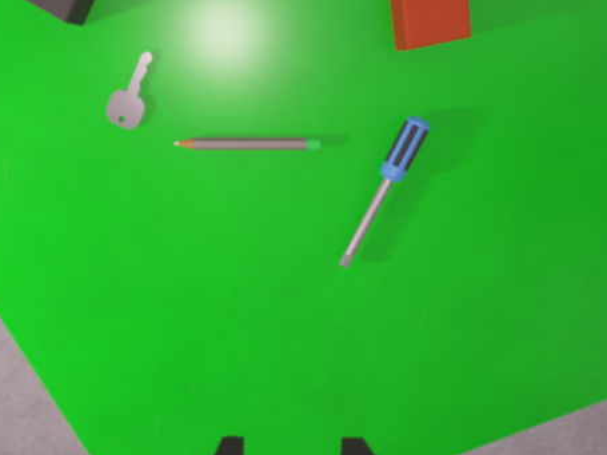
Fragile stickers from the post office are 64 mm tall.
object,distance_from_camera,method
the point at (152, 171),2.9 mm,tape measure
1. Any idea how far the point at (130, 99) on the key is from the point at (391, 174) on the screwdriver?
Roughly 184 mm.
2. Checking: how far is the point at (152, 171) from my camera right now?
Roughly 380 mm. The 2.9 mm figure must have the wrong number or unit.
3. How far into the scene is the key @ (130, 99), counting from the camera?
Roughly 360 mm.
